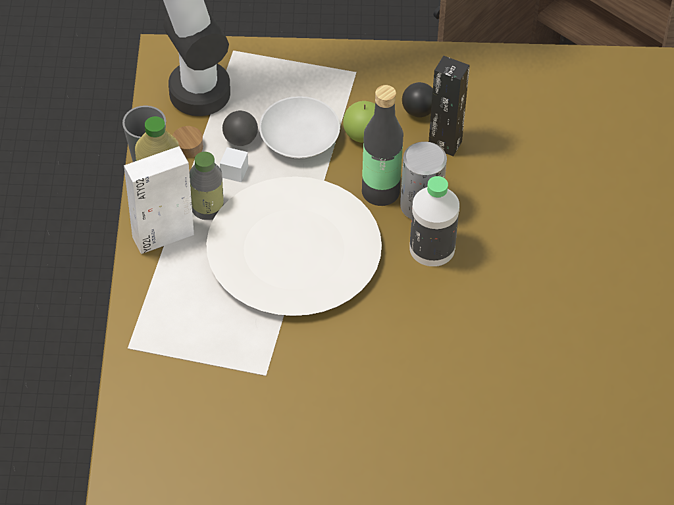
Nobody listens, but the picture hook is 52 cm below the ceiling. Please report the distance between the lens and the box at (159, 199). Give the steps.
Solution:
Actual span ≈ 9.4 cm
Endpoints: (128, 203), (190, 196)
Span in pixels = √((190 − 128)² + (203 − 196)²) = 62 px
Focal length ≈ 1900 px
Depth = focal length × actual span ÷ span in pixels = 1900 × 9.4 ÷ 62 = 288.1 cm
